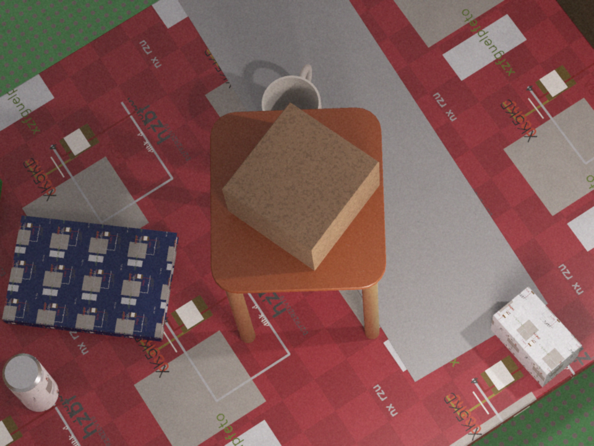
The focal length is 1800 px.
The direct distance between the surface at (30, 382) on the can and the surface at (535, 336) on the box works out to 0.7 meters.
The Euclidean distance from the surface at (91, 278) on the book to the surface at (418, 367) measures 0.5 meters.
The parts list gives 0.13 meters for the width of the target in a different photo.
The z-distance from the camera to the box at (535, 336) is 2.4 meters.
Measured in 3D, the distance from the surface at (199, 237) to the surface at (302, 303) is 0.2 meters.
